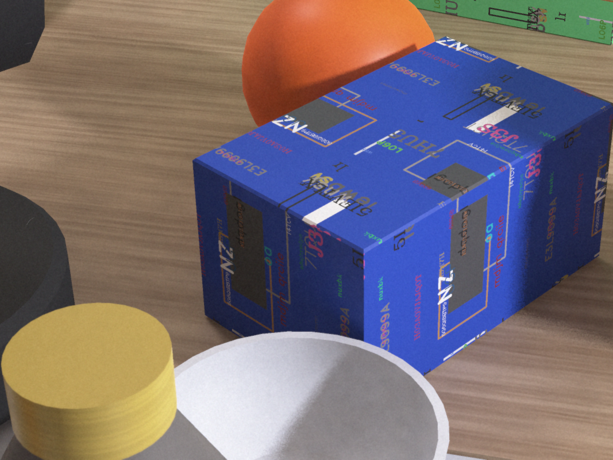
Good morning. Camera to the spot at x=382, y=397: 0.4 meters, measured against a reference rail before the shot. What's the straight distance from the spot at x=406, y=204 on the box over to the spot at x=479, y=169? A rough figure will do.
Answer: 0.03 meters
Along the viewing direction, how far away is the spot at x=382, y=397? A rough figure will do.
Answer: 0.4 meters
